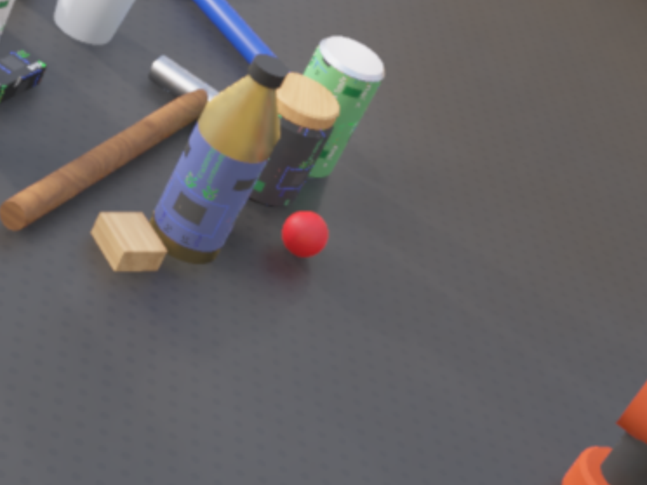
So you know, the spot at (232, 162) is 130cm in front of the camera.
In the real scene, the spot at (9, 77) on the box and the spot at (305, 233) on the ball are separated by 29cm, point to point.
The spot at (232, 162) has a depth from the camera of 130cm.
